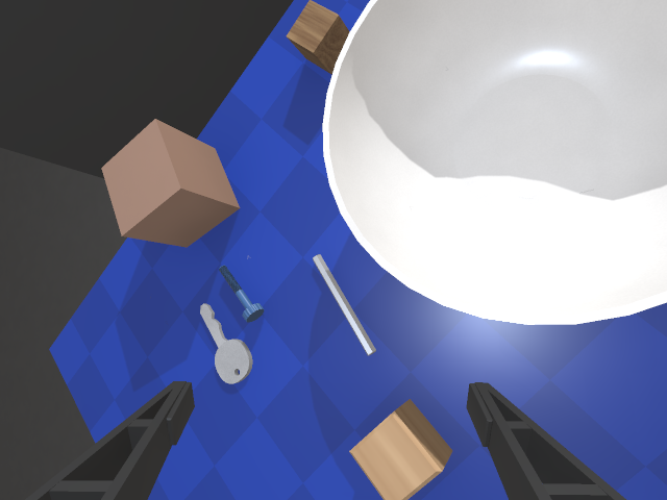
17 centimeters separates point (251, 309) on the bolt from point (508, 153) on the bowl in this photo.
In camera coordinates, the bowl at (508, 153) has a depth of 21 centimeters.
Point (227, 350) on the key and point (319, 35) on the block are 20 centimeters apart.
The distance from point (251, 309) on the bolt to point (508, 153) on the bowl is 17 centimeters.
